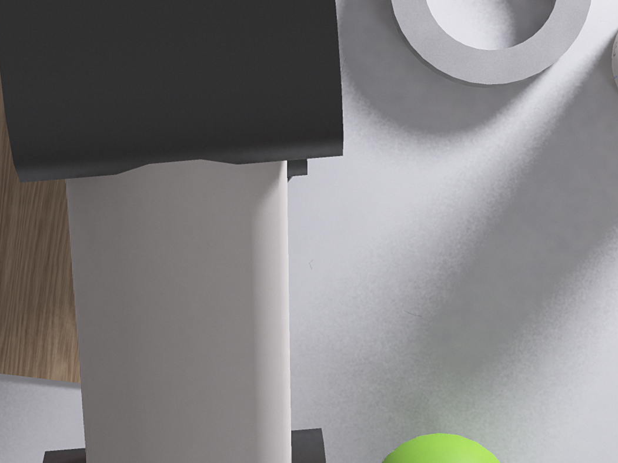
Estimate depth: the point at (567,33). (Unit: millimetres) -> About 1580 mm.
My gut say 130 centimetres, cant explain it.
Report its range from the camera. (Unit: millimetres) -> About 1580 mm.
